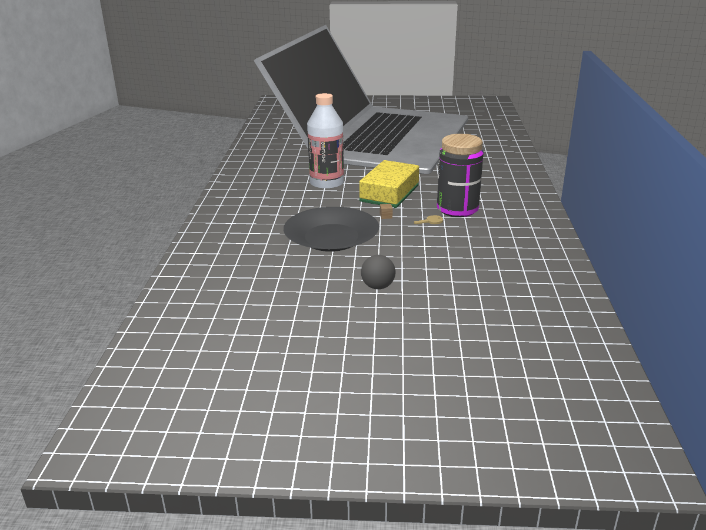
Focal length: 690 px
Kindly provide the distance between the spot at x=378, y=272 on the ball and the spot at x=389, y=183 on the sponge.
300 mm

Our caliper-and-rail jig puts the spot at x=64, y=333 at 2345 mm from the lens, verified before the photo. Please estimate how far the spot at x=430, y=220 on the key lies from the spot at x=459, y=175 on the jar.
96 mm

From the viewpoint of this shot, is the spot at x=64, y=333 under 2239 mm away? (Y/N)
N

